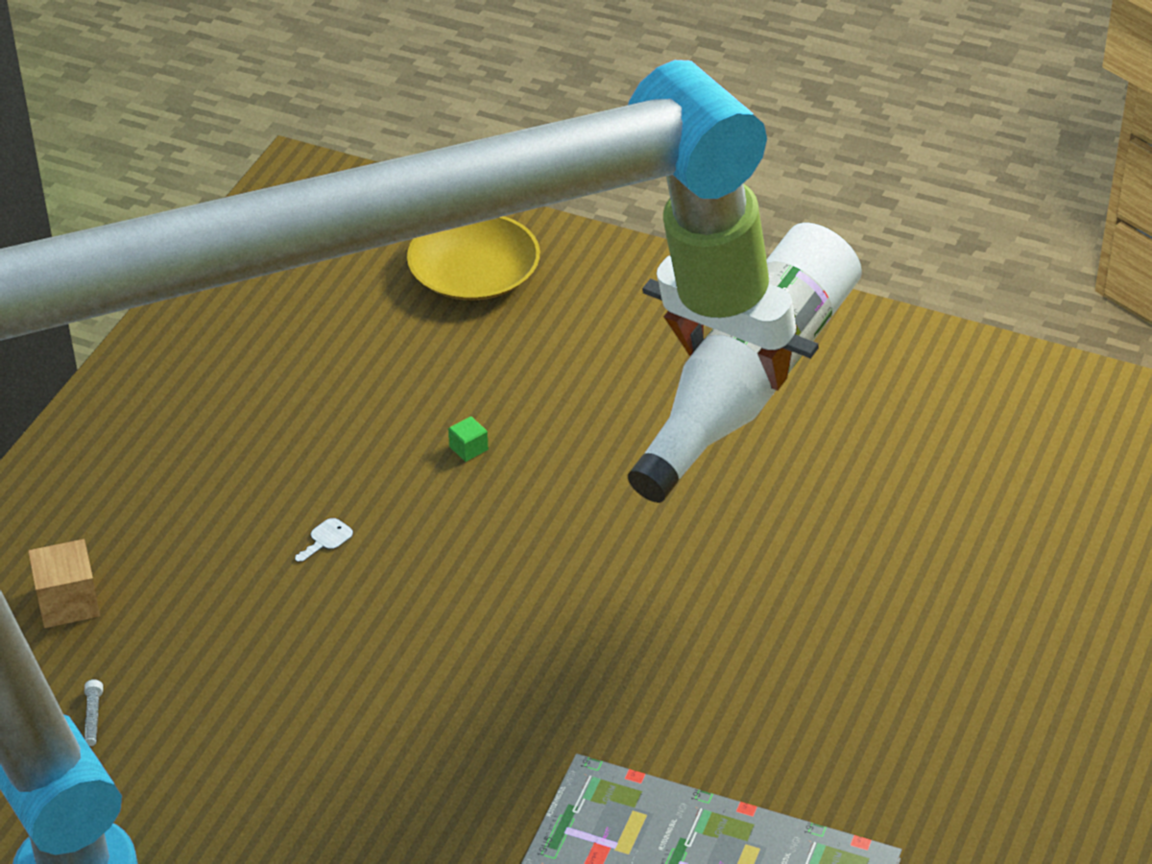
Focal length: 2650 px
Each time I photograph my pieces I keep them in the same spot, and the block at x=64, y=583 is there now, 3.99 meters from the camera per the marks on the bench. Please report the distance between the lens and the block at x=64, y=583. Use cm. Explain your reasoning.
Depth = 399.0 cm (your figure)
There's nothing to calculate: the depth is 399.0 cm.
